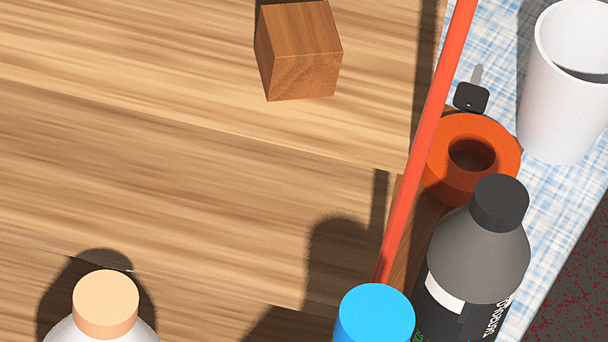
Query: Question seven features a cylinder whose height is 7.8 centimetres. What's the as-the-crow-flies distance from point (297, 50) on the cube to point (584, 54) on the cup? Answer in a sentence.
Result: The distance from point (297, 50) on the cube to point (584, 54) on the cup is 41.3 centimetres.
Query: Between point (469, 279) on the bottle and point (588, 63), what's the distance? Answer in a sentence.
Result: The direct distance between point (469, 279) on the bottle and point (588, 63) works out to 25.7 centimetres.
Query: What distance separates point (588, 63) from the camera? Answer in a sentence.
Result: The depth at point (588, 63) is 104.3 centimetres.
